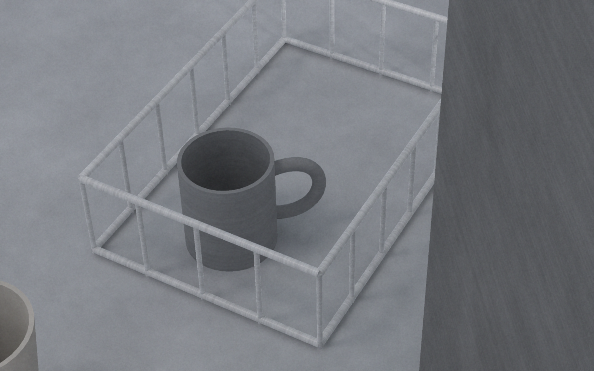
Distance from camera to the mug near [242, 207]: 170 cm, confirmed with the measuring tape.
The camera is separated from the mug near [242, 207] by 170 cm.
